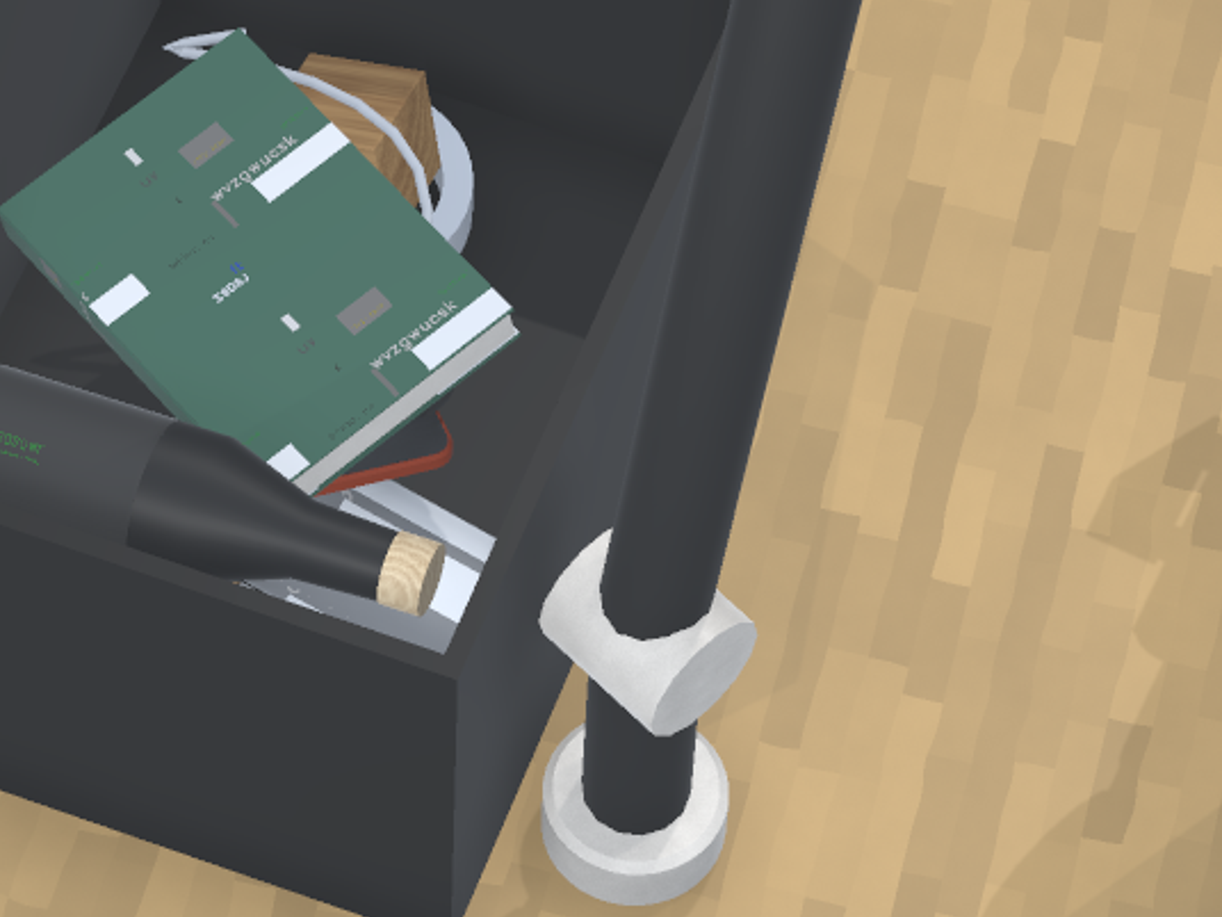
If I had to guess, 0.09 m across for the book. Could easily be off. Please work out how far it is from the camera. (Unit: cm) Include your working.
Physical size ~ 13.0 cm
Endpoints: (141, 380), (372, 167)
Apparent size = sqrt((372 - 141)**2 + (380 - 167)**2) = 314 px
Focal length ~ 6310 px
Distance from the camera = focal length * physical size / apparent size = 6310 * 13.0 / 314 = 261.2 cm
